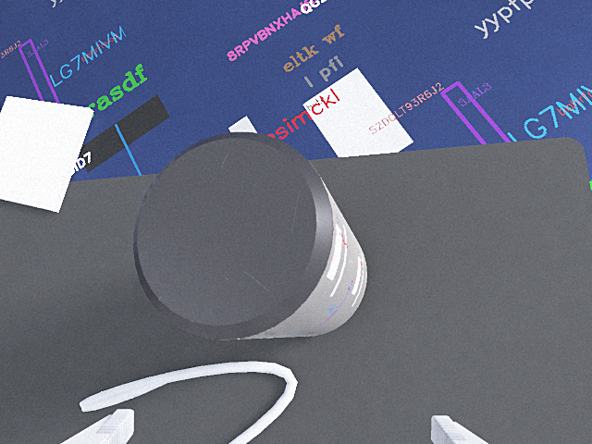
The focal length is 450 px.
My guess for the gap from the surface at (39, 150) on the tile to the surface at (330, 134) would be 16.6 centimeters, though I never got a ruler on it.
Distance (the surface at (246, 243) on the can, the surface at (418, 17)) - 21 centimeters.
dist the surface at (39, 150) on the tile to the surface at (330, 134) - 20.2 centimeters.
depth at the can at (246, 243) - 13.4 centimeters.
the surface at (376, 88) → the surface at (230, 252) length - 17.4 centimeters.
